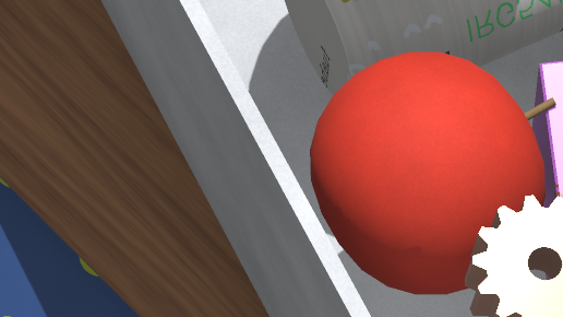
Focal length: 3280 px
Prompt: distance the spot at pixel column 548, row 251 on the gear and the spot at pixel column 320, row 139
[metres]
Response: 0.08

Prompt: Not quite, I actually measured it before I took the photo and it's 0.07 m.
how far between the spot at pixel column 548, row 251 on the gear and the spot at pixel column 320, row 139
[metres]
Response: 0.07

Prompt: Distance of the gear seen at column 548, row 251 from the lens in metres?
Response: 0.819

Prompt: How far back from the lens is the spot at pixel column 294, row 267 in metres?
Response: 0.816

